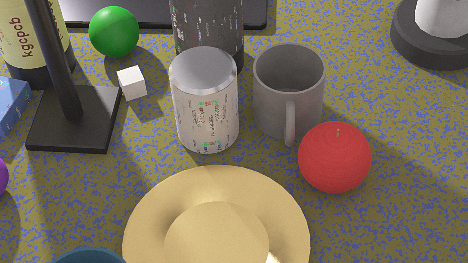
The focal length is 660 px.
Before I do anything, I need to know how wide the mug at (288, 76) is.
8 centimeters.

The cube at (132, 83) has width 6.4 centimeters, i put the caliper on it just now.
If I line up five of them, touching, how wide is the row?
32 centimeters.

